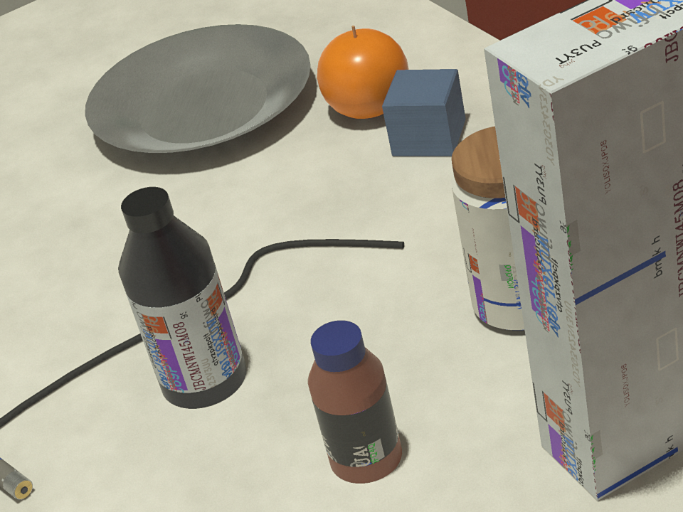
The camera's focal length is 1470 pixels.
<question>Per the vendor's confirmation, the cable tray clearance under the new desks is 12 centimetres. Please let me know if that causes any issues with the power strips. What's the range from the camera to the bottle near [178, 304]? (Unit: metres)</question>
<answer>0.914 meters</answer>
